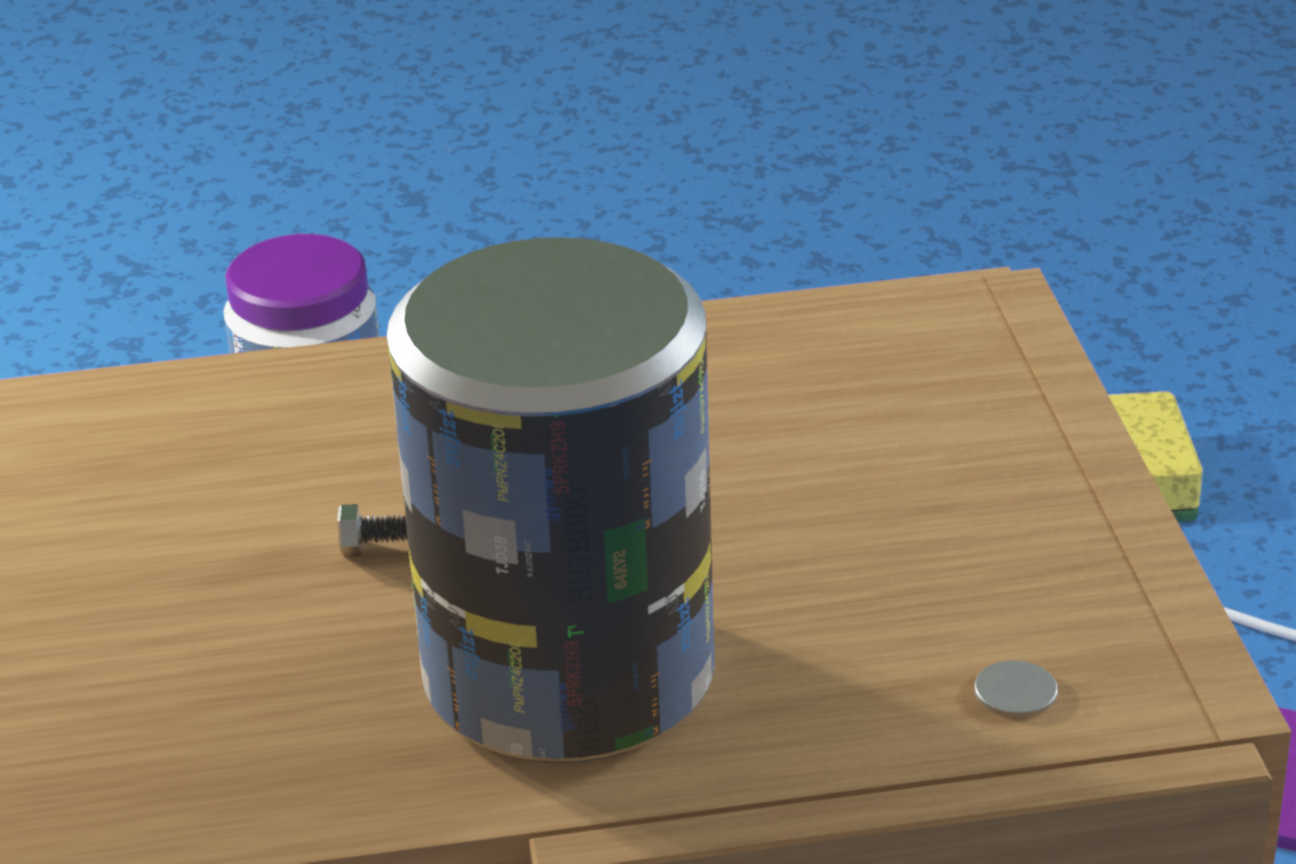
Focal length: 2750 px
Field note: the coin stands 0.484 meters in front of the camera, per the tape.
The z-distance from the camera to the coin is 0.484 meters.
